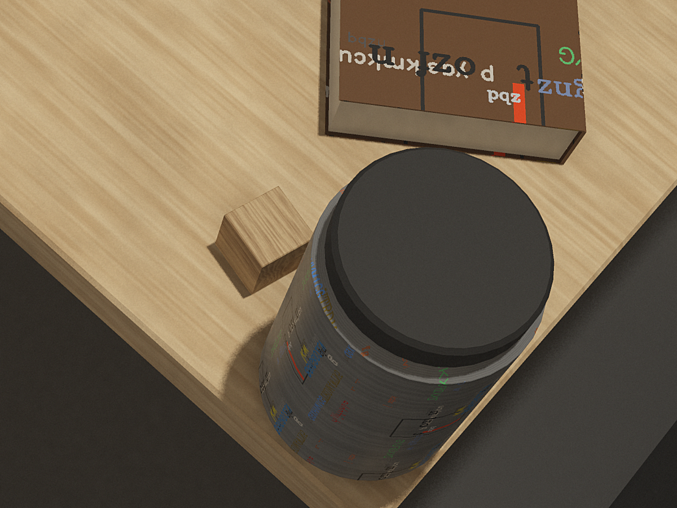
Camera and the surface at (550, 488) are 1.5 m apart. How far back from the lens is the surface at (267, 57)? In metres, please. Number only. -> 0.665
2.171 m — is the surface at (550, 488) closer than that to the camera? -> yes
